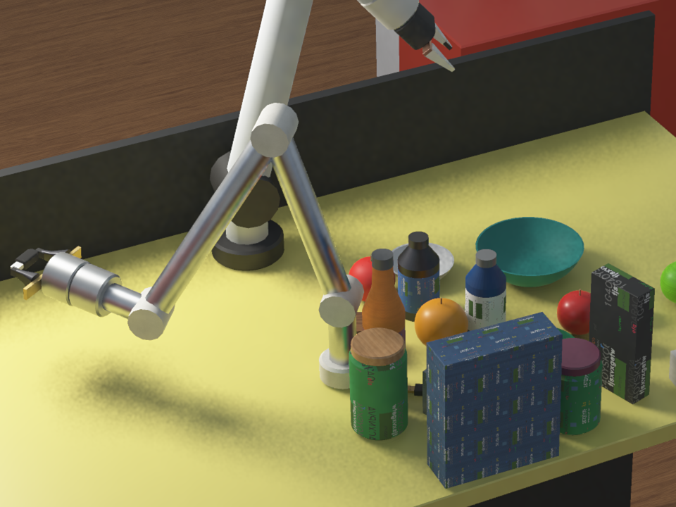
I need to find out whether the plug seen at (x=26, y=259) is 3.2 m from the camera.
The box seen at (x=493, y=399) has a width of 0.18 m.
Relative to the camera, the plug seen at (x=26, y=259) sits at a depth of 3.42 m.
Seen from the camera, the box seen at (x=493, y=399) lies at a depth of 3.18 m.
